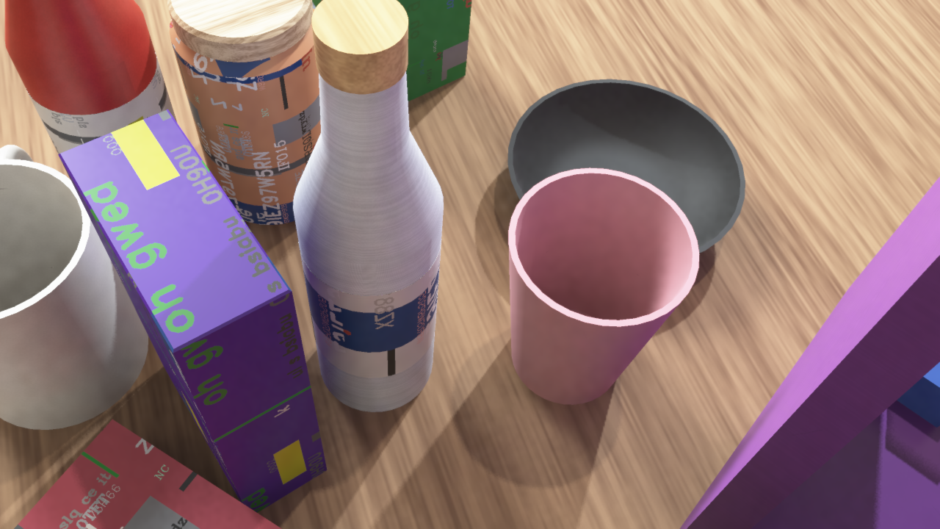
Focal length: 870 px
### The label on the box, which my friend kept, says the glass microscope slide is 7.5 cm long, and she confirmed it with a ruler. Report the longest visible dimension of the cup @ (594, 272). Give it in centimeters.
11.4 cm

